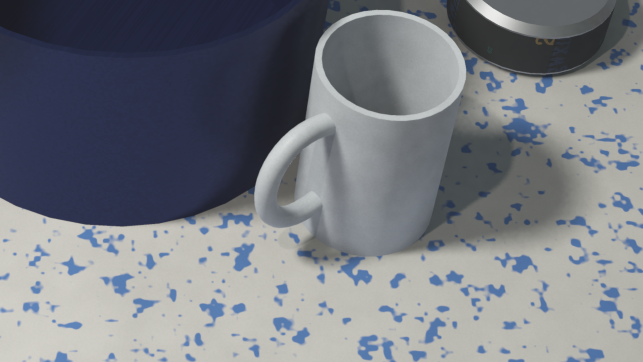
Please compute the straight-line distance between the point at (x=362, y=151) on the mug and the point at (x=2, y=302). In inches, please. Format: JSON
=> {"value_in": 6.8}
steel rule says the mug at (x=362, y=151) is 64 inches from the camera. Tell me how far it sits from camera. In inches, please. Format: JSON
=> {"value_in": 64}
